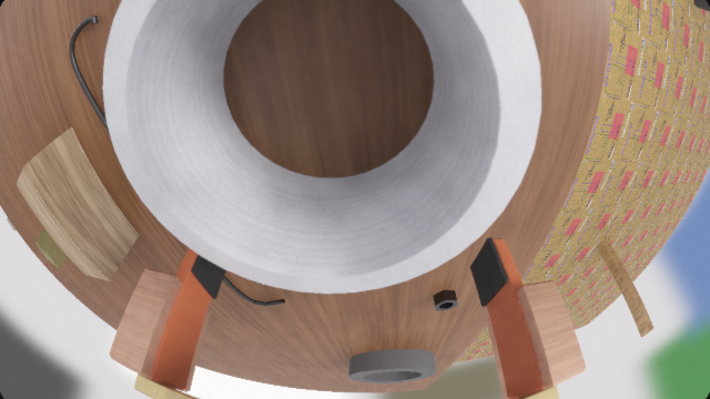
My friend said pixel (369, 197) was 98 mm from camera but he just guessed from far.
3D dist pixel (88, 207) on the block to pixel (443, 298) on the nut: 246 mm
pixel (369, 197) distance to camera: 87 mm
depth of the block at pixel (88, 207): 95 mm
